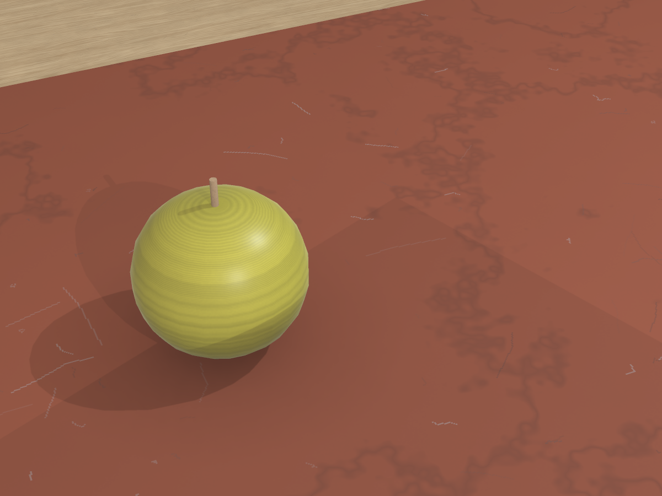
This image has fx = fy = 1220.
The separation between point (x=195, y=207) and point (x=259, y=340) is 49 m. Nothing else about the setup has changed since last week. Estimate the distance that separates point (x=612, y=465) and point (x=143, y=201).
220mm
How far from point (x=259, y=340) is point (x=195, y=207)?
I think there's been a mix-up: it looks like 49mm, not 49 m.
